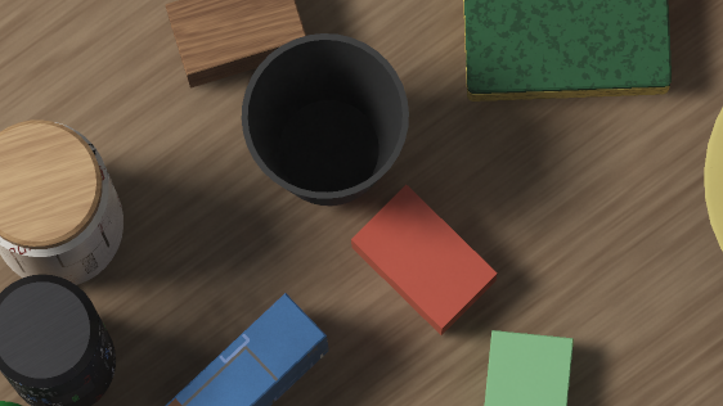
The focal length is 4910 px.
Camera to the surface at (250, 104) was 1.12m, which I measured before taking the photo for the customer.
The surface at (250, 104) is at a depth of 1.12m.
